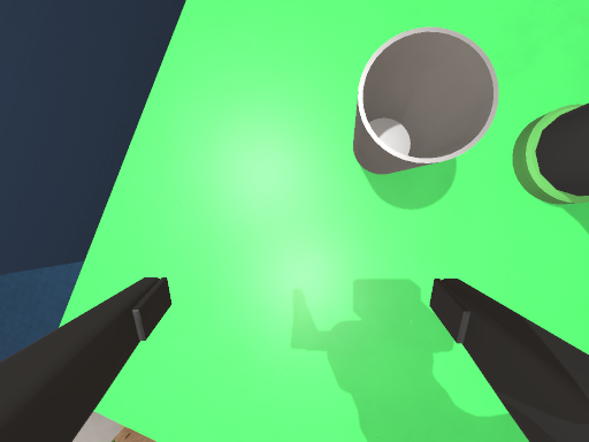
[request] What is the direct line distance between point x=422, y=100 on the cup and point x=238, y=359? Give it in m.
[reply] 0.302 metres
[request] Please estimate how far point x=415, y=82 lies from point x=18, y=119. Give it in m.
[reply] 0.555 metres
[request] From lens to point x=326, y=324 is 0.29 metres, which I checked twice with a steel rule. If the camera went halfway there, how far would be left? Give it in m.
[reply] 0.145 metres
